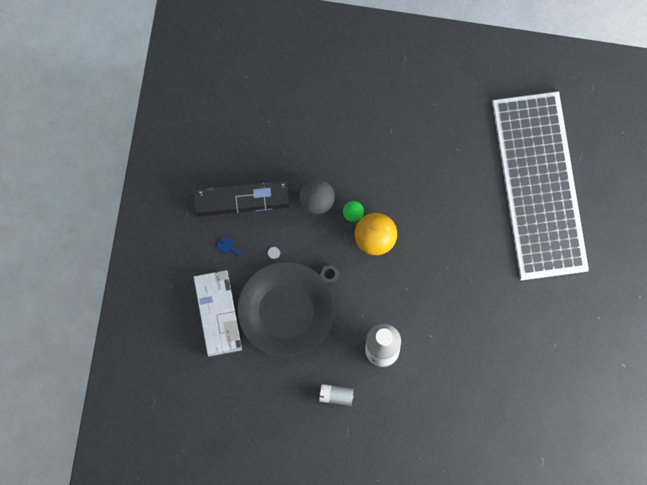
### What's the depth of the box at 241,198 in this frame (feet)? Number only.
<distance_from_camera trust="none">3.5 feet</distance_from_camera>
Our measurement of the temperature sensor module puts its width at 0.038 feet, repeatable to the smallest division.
13.1

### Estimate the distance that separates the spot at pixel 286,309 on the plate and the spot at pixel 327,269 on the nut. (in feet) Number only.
0.4

